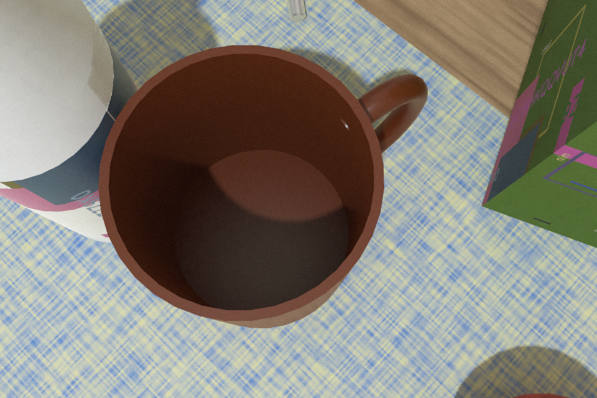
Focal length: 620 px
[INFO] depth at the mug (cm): 28.8
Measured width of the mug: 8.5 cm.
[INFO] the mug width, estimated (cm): 8.5
